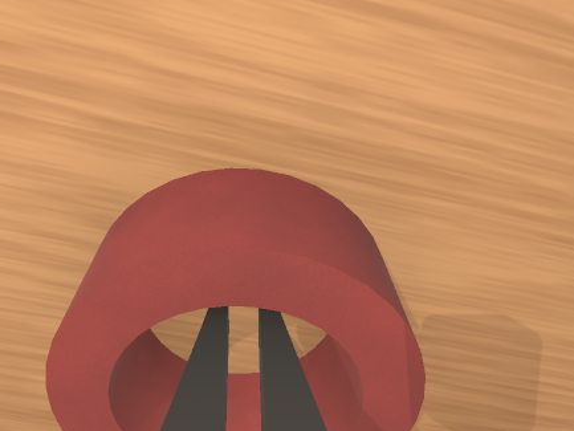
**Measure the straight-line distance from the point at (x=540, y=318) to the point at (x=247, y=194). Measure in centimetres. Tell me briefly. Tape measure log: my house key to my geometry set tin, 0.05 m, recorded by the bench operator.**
About 13.2 cm.

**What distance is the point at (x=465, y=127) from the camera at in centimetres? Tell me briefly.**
It's about 15.6 cm away.

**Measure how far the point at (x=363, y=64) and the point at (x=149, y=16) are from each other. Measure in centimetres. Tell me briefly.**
Around 6.2 cm.

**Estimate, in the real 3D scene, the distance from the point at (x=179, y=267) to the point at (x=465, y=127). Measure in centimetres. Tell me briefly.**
About 9.8 cm.

